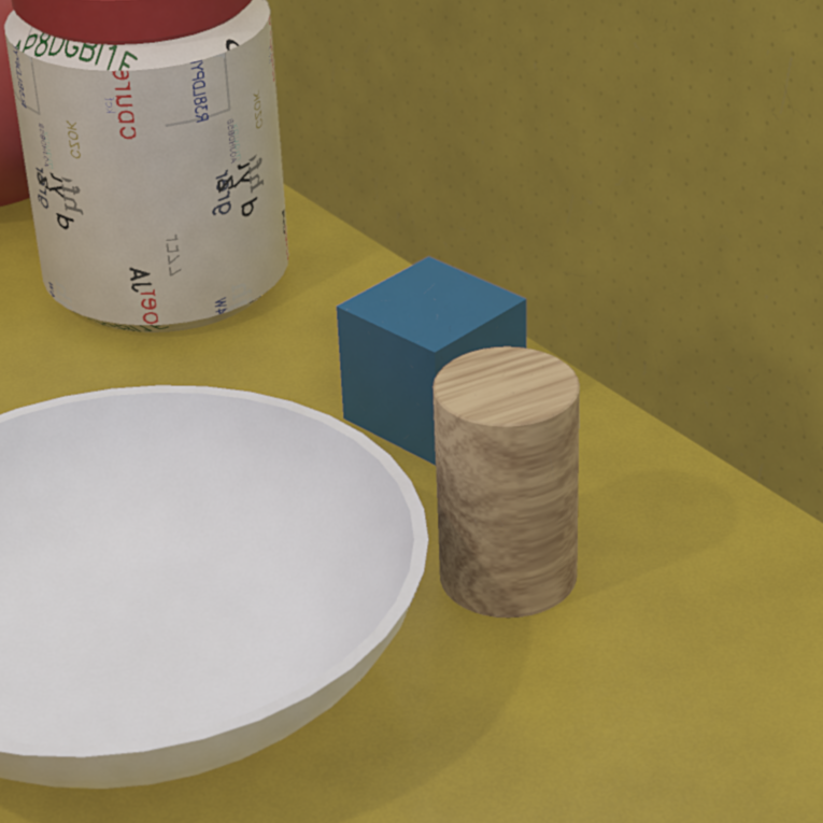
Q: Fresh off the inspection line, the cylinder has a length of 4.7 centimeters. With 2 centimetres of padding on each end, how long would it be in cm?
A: 8.7
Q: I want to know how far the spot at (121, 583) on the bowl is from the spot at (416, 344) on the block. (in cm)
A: 7.1
